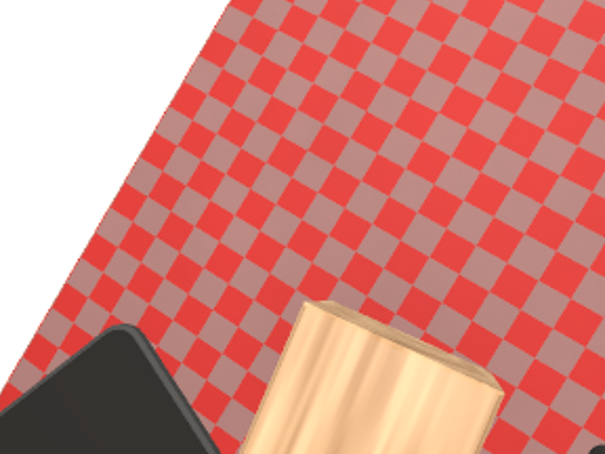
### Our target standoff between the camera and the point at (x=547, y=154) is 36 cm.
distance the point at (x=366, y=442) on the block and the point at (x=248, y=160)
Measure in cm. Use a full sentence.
The 3D distance between the point at (x=366, y=442) on the block and the point at (x=248, y=160) comes to 12.4 cm.

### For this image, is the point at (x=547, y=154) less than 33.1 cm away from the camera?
Yes

